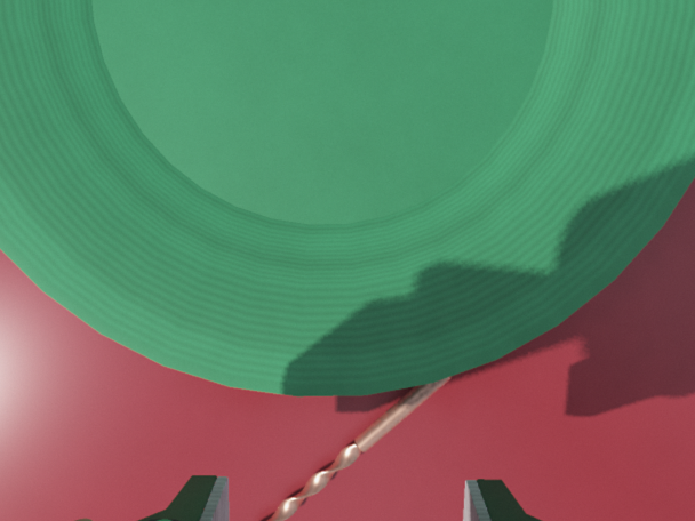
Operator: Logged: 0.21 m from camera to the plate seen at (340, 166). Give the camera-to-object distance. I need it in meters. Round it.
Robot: 0.21 m
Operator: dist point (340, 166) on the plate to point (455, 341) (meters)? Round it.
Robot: ~0.07 m
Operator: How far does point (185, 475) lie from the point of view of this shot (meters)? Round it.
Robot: ~0.24 m
